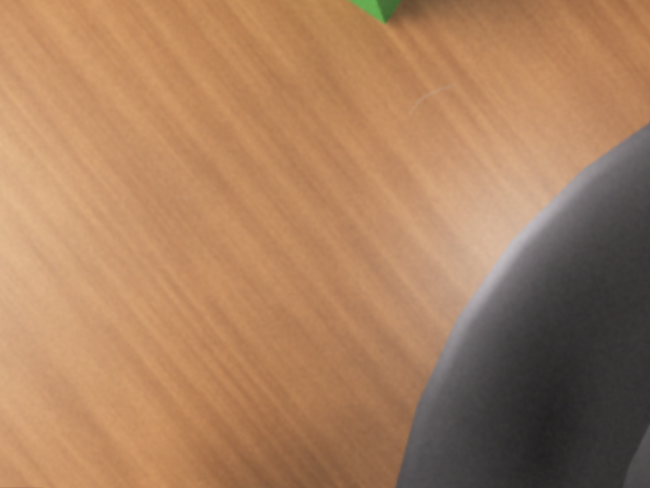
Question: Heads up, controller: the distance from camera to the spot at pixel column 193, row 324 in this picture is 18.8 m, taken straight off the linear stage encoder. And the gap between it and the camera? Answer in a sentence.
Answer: It looks closer to 18.8 cm, so I'd double-check that 18.8 m.

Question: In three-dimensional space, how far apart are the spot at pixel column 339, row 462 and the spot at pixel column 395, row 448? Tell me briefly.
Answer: Somewhere around 1.1 cm.

